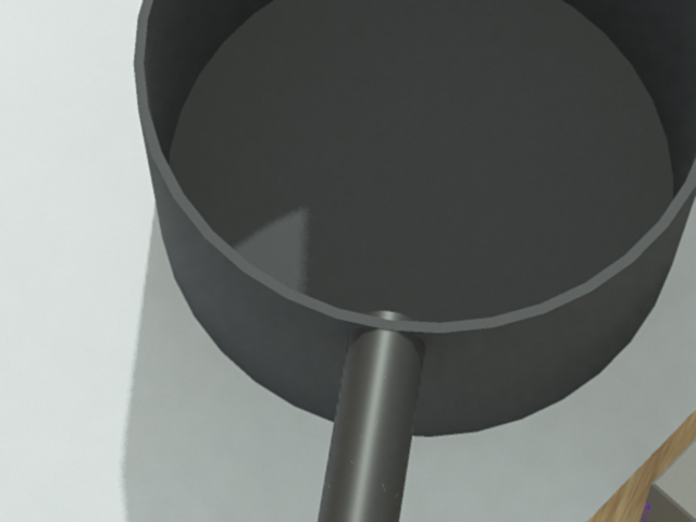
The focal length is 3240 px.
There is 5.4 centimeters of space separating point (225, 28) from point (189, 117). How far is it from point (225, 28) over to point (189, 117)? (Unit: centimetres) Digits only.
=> 5.4
